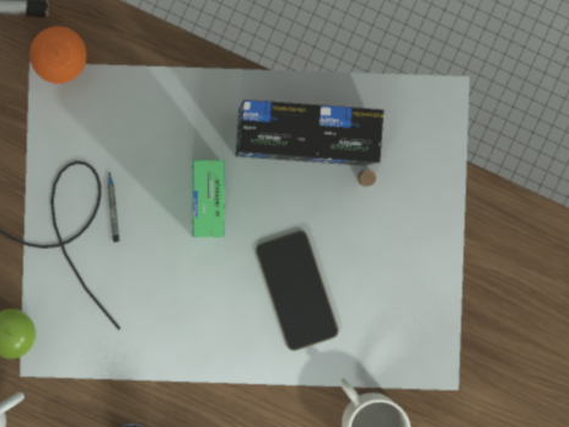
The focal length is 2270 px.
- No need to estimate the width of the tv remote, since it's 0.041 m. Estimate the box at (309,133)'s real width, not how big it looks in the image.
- 0.07 m
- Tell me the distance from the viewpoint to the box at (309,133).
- Depth: 2.65 m.
